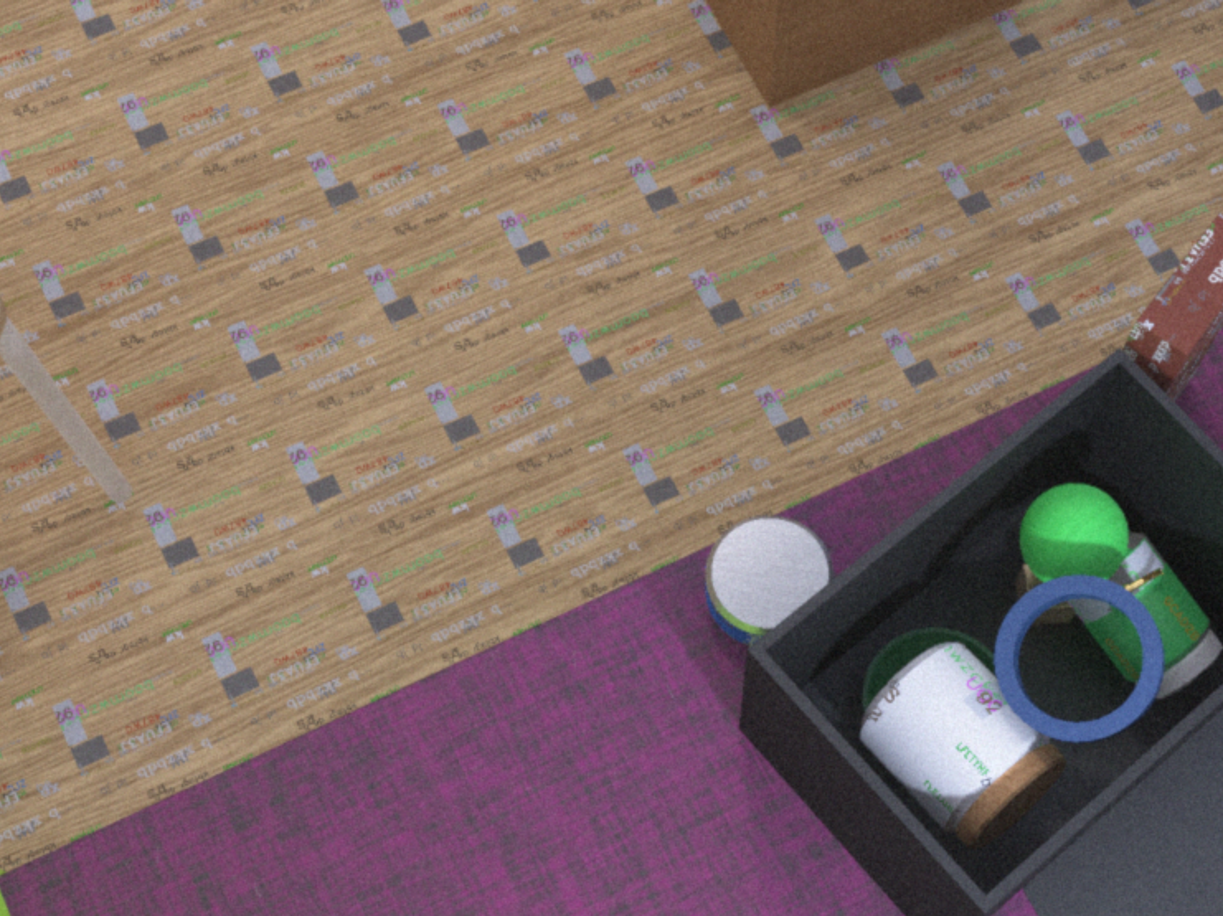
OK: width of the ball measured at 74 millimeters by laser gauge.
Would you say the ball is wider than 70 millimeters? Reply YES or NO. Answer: YES
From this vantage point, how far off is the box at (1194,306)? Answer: 1291 millimeters
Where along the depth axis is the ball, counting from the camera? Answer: 1285 millimeters
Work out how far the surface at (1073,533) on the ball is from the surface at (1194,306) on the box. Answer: 183 millimeters
